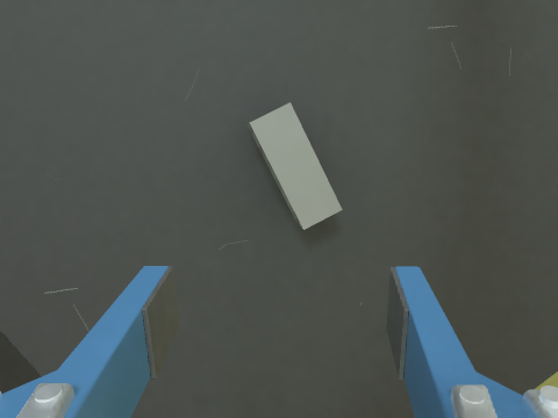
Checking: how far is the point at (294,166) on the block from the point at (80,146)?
16.5 cm
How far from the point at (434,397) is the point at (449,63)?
36.1 cm
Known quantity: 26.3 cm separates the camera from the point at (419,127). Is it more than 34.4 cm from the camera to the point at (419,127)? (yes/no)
No
